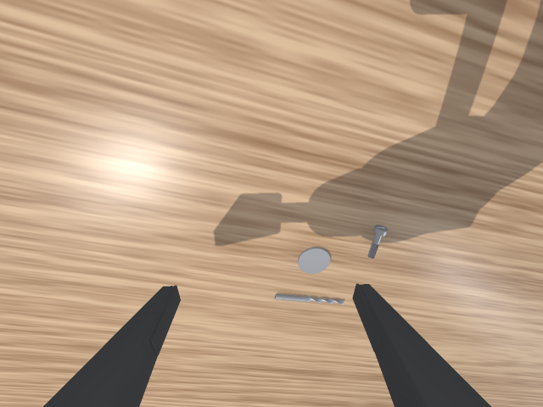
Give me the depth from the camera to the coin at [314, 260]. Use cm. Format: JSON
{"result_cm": 17}
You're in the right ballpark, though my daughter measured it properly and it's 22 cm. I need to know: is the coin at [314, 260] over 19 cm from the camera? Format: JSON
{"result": true}
